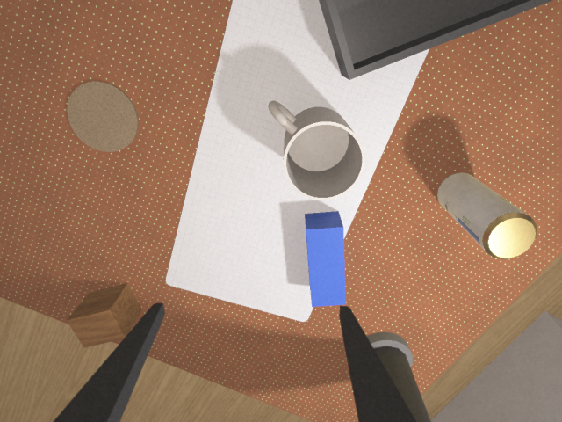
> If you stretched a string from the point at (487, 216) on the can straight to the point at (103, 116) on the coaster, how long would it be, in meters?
Roughly 0.453 m.
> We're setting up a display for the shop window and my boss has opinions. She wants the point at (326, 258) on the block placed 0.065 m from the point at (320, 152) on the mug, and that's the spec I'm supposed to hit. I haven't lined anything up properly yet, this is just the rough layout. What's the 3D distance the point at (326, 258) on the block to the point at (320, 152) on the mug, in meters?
Roughly 0.135 m.
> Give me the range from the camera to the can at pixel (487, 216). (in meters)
Roughly 0.38 m.
